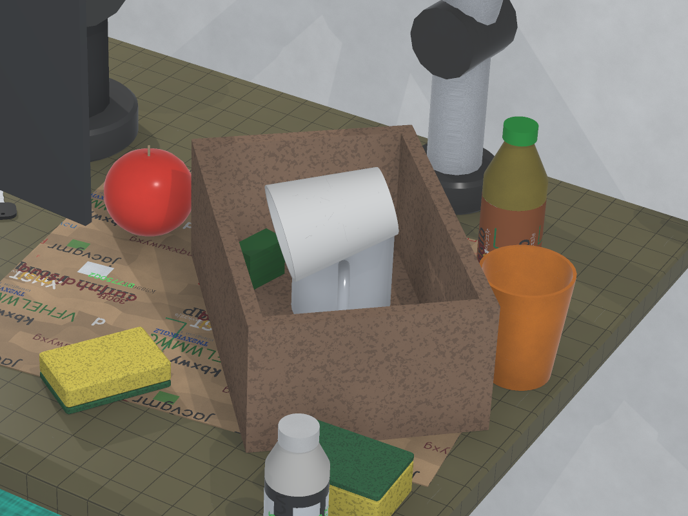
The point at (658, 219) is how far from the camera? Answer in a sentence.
Along the camera's viewing axis, the point at (658, 219) is 6.6 ft out.

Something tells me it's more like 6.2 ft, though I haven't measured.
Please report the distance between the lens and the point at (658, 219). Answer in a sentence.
Seen from the camera, the point at (658, 219) lies at a depth of 6.6 ft.

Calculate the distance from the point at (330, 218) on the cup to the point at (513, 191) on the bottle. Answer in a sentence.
Measured in 3D, the distance from the point at (330, 218) on the cup to the point at (513, 191) on the bottle is 0.6 ft.

